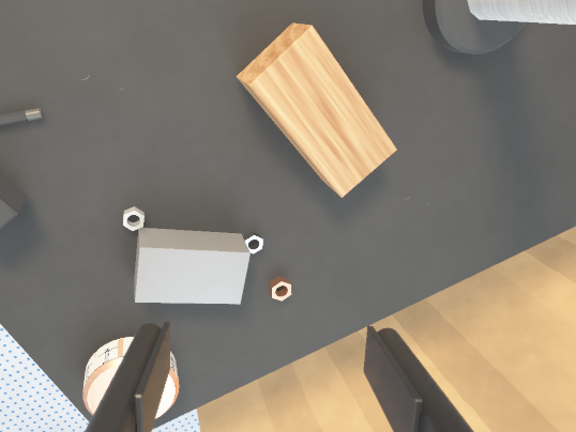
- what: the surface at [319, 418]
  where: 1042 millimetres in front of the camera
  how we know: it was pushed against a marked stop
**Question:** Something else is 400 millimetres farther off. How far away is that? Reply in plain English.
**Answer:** It works out to 1442 millimetres.

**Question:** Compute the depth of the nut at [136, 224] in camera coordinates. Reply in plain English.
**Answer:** 474 millimetres from the camera.

